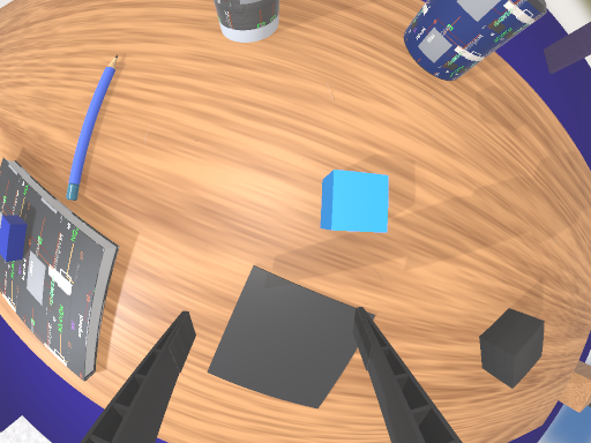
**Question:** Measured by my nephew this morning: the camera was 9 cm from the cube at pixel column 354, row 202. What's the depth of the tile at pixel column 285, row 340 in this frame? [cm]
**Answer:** 11

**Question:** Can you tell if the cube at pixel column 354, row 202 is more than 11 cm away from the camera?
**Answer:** no

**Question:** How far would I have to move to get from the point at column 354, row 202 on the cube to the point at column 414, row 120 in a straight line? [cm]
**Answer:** 7

